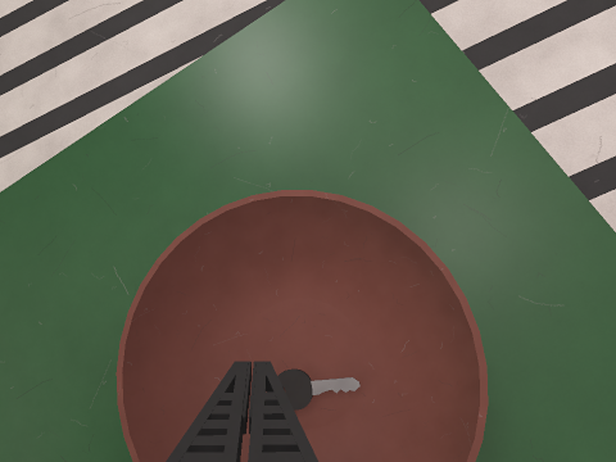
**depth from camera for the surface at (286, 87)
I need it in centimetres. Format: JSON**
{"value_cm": 27.1}

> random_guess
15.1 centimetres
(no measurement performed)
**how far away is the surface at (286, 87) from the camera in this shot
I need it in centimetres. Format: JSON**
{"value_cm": 27.1}

